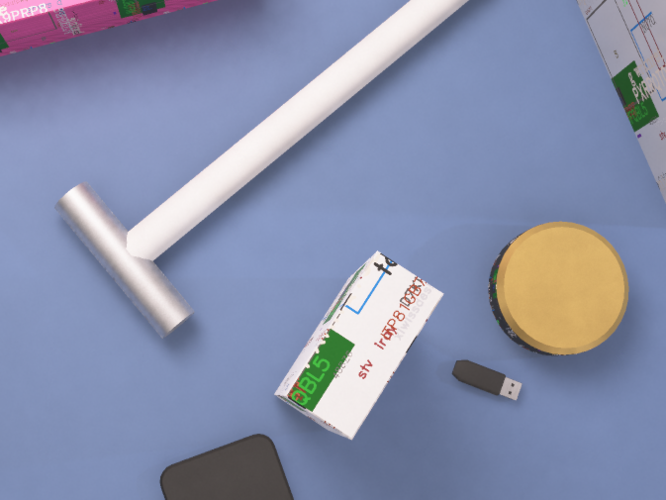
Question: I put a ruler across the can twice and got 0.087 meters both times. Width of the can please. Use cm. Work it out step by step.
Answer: Real size ≈ 8.7 cm (from the question)
There's nothing to calculate: the width is 8.7 cm.
